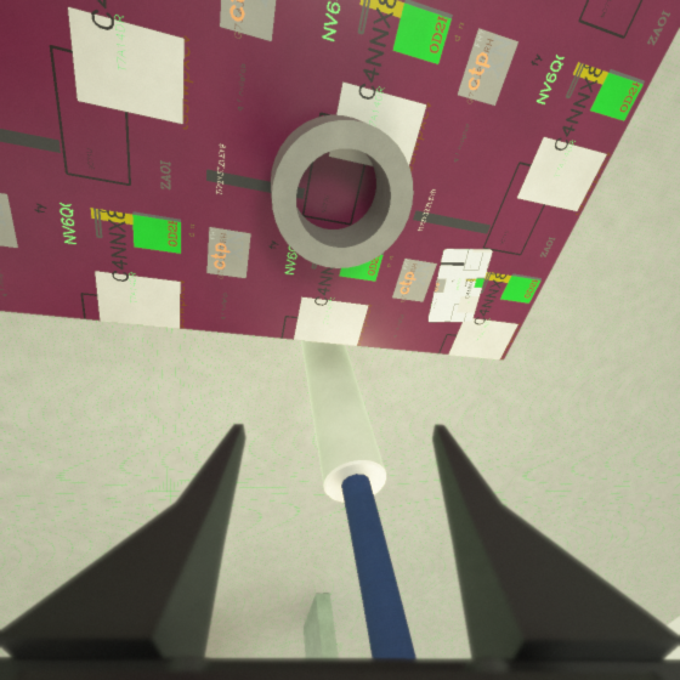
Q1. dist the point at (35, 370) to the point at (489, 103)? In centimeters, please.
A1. 155.8 centimetres.

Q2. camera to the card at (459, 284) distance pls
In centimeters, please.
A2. 42.9 centimetres.

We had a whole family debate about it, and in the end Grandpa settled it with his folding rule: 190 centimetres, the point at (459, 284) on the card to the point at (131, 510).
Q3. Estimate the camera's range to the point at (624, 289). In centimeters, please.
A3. 154.8 centimetres.

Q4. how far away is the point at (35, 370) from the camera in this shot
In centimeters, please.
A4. 132.1 centimetres.

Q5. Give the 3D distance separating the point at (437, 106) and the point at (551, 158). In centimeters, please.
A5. 12.4 centimetres.

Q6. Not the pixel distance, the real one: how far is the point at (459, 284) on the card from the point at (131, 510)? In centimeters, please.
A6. 190 centimetres.

